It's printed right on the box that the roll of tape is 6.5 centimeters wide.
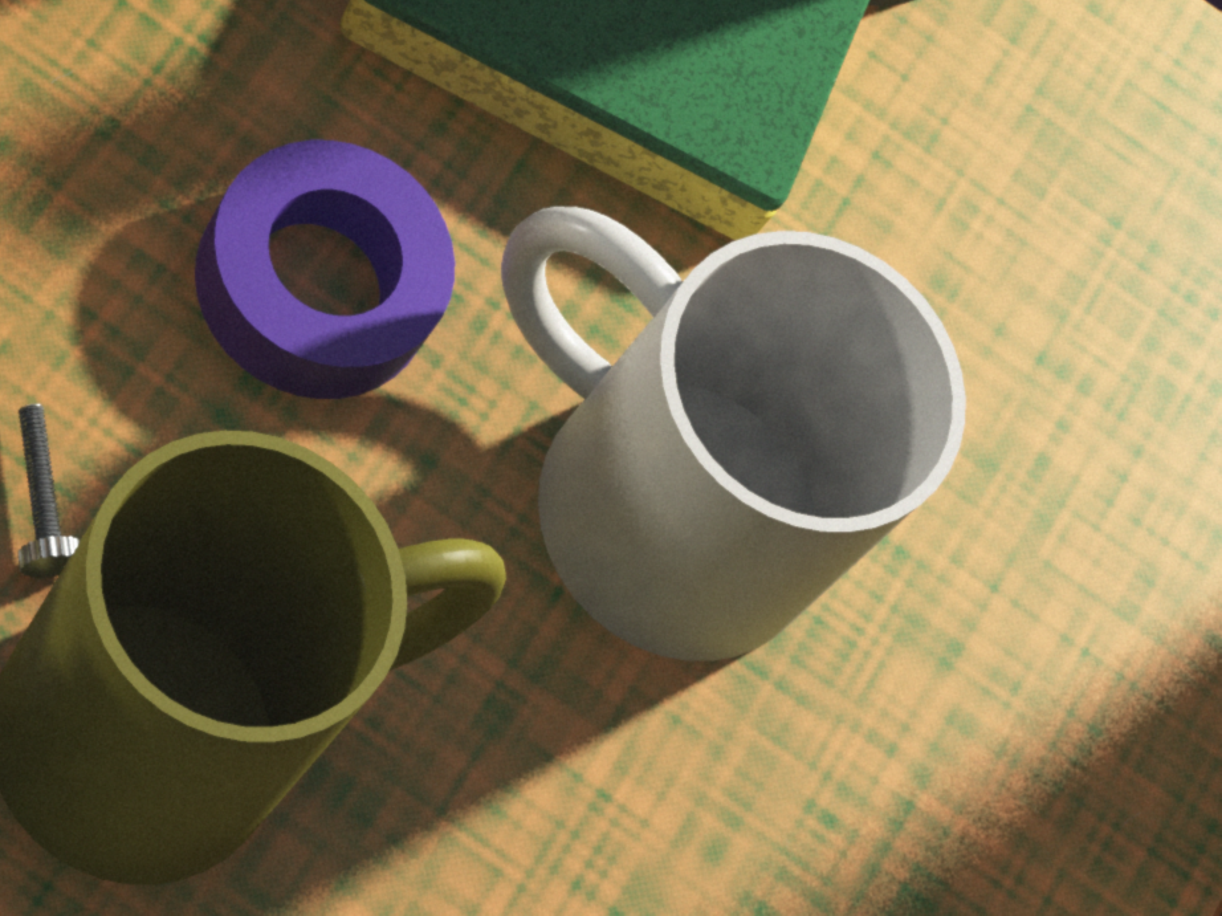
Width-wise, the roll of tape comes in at 6.5 centimeters.
